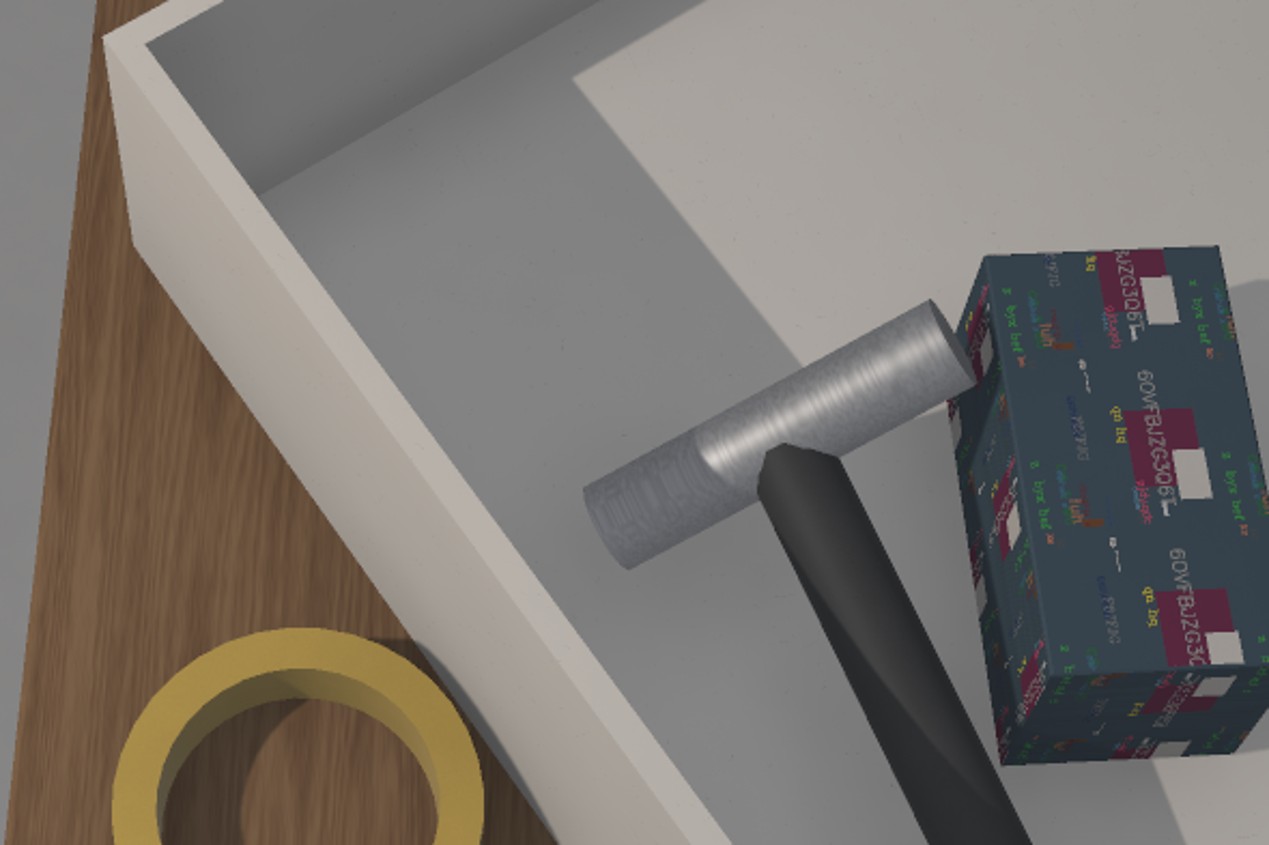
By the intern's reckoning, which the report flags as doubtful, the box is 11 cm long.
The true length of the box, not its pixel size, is 14.1 cm.
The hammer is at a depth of 83.4 cm.
